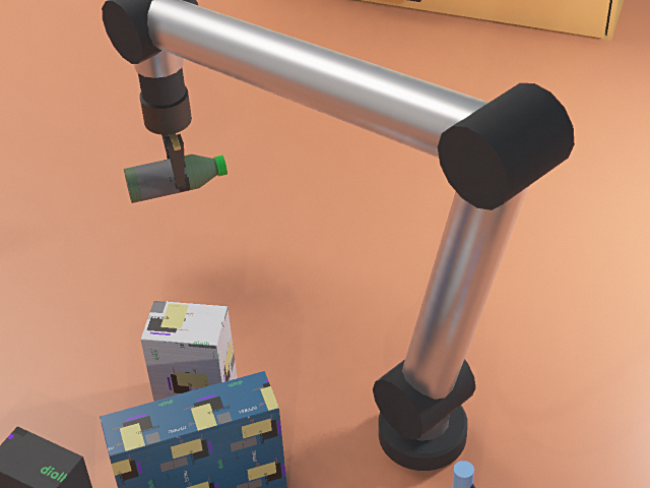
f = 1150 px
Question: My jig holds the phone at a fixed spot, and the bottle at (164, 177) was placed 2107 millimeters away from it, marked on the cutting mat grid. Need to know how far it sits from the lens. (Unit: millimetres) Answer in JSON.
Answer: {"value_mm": 2107}

